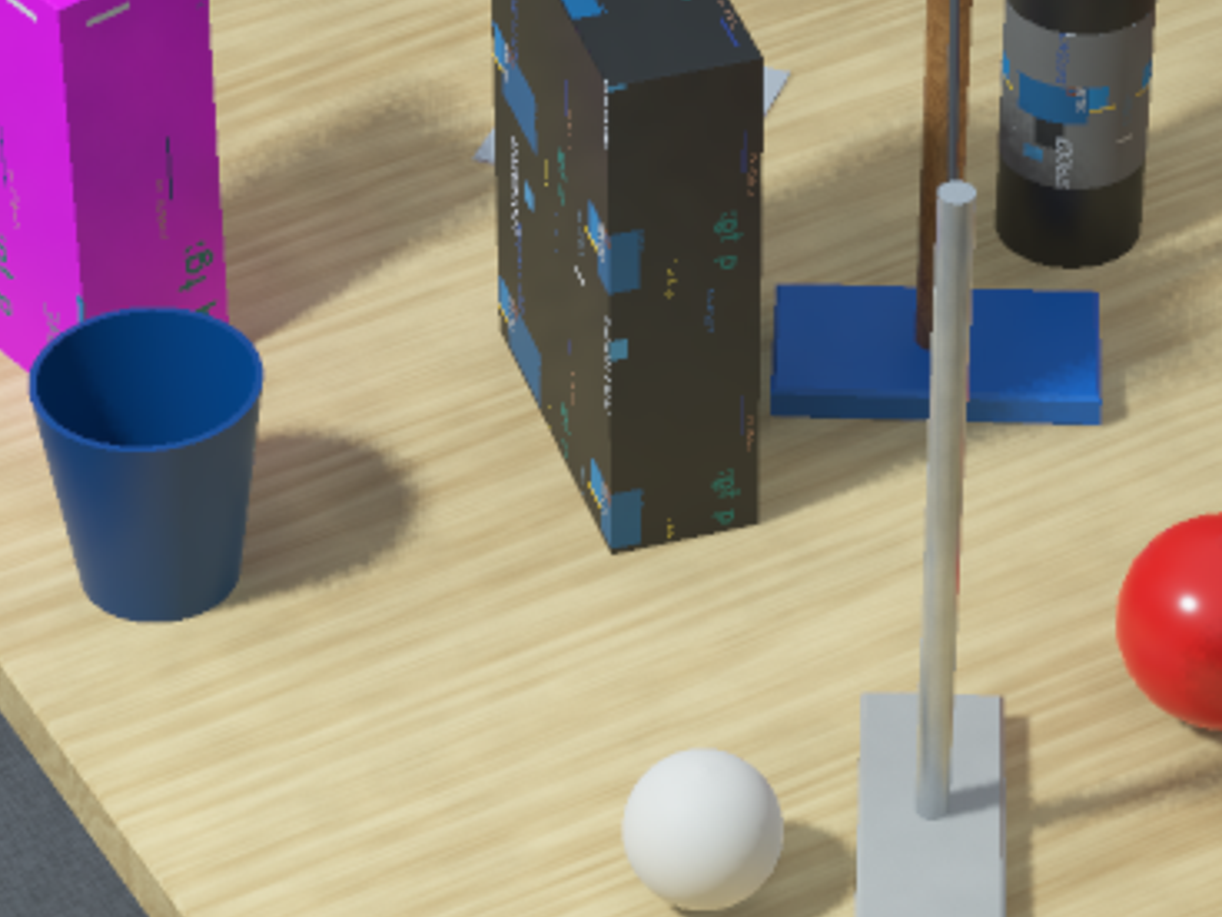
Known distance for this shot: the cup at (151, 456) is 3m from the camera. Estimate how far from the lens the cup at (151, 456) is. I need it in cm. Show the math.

Depth ≈ 300.0 cm (from the question)
No estimate is needed, so the answer is 300.0 cm.
